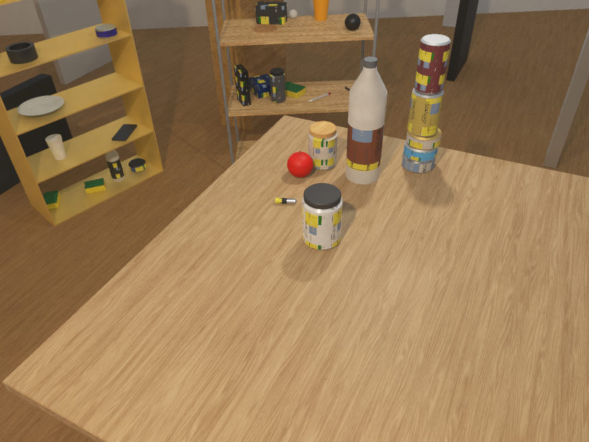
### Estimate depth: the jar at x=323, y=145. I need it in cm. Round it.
129 cm

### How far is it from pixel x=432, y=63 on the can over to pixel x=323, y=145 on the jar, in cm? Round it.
32 cm

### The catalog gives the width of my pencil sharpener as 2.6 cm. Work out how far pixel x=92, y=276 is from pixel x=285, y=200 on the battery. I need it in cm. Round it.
107 cm

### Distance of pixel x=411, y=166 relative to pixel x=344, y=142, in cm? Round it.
23 cm

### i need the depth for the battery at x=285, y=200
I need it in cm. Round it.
122 cm

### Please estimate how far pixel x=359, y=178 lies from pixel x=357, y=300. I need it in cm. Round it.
40 cm

